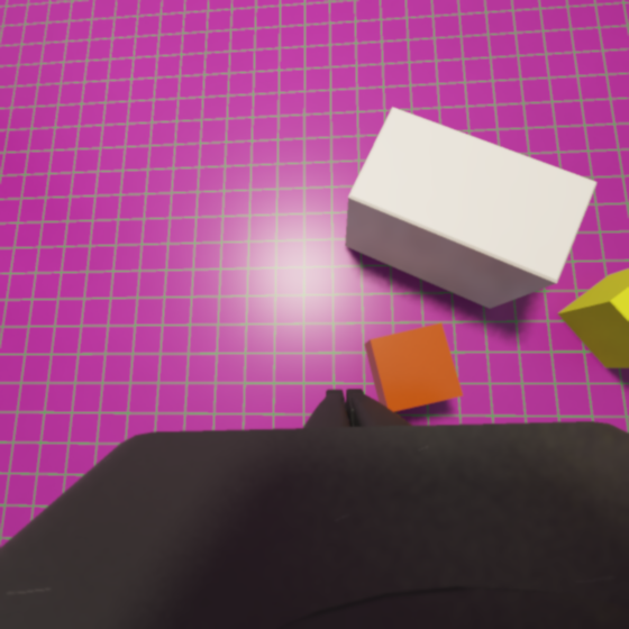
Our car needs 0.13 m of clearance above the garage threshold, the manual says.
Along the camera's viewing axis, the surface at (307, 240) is 0.171 m out.
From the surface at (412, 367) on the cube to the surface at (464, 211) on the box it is 0.06 m.
